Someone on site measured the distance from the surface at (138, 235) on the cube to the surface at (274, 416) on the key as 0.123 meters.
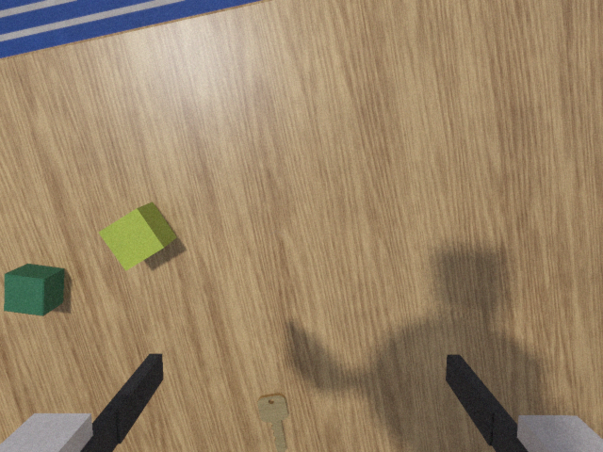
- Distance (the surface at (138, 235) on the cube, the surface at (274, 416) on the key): 0.123 meters
